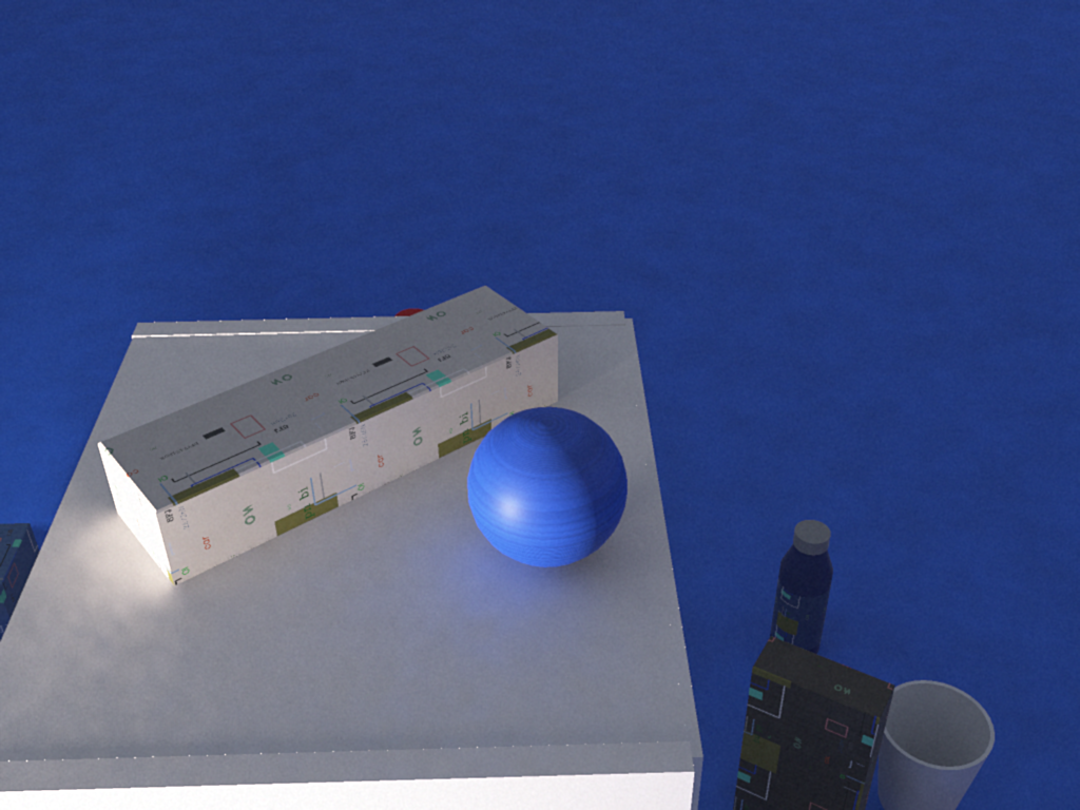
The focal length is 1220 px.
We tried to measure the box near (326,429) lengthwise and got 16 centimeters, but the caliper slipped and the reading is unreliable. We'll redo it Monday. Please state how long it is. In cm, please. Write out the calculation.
Distance ≈ 48.0 cm
Edge pixels: (123, 520), (539, 322)
Size in the image = √((539 − 123)² + (520 − 322)²) = 461 px
Physical size = distance × size in the image ÷ focal length = 48.0 × 461 ÷ 1220 = 18.1 cm
